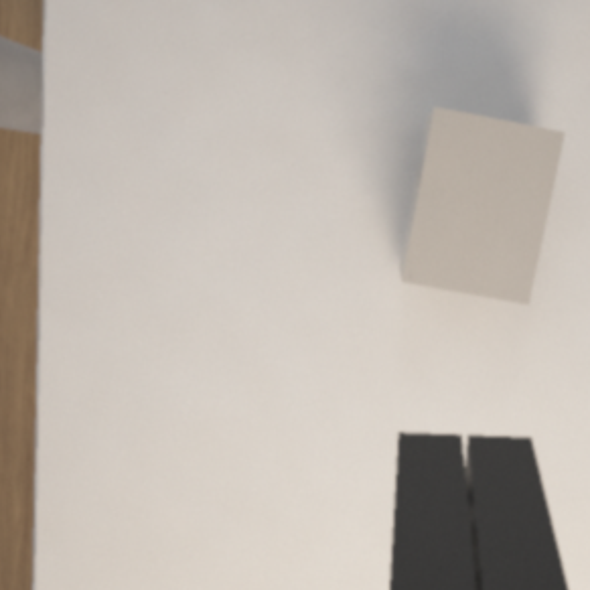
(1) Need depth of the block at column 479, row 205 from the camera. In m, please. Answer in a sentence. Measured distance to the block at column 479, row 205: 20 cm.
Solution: That's given as 0.2 m.
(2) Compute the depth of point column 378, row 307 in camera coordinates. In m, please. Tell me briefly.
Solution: 0.247 m.
